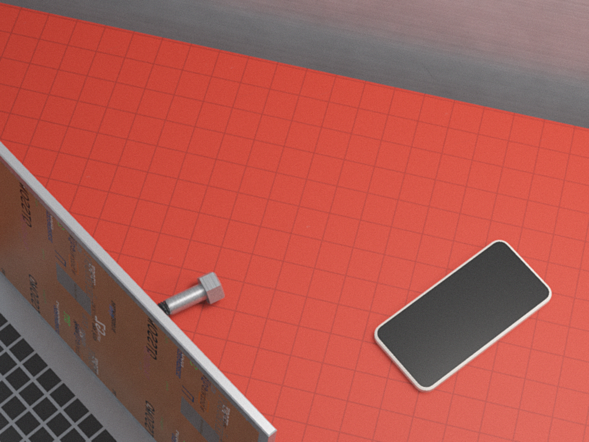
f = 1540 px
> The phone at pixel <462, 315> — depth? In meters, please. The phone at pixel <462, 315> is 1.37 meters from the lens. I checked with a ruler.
1.37 meters.
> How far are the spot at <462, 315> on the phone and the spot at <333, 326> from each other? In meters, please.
0.11 meters.
